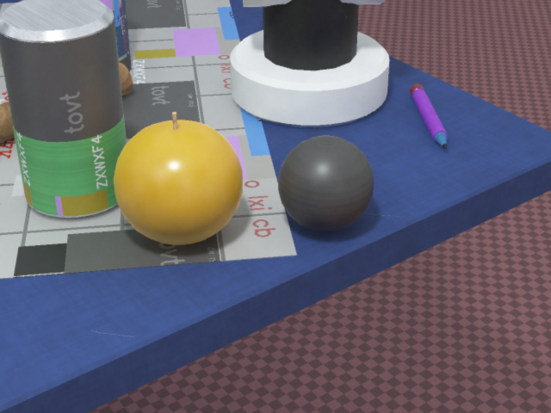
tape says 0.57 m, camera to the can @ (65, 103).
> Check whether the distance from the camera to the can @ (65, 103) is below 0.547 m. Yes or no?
no
